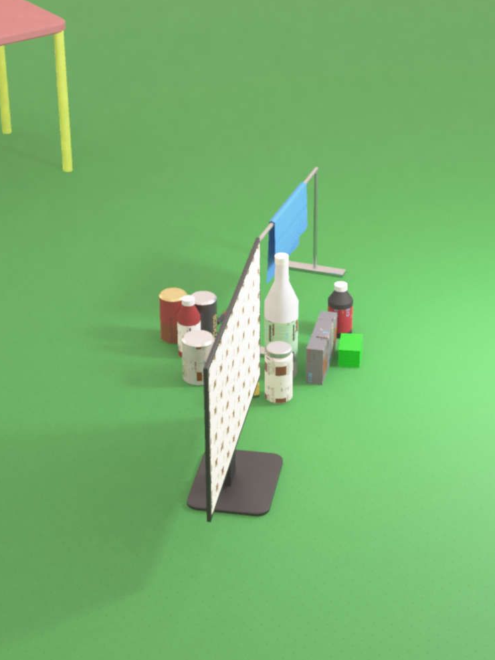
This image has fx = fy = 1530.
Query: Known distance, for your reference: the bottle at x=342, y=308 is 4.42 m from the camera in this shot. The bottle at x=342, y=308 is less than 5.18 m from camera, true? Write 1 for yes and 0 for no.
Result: 1
